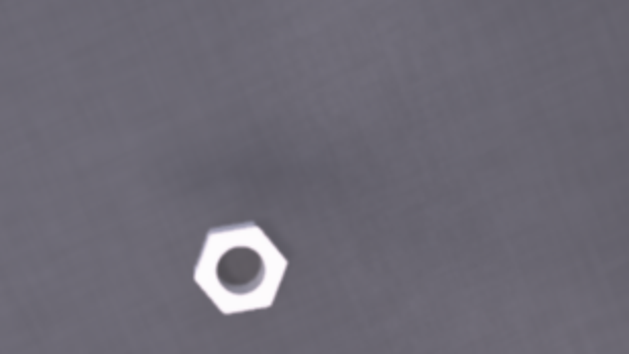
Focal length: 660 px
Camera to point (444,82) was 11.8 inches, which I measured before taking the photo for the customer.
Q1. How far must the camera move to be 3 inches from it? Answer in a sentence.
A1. That would be 8.8 inches.

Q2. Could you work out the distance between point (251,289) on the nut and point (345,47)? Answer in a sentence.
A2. Point (251,289) on the nut and point (345,47) are 4.4 inches apart.

